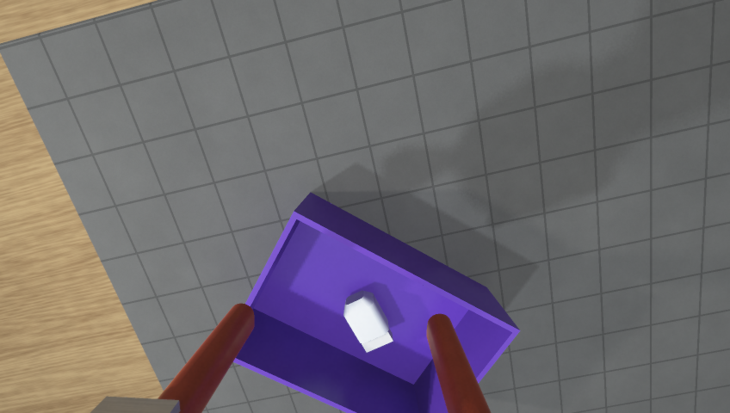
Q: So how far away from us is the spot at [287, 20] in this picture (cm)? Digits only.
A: 18.5
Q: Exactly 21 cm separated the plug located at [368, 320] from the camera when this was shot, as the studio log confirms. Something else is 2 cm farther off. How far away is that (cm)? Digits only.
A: 23
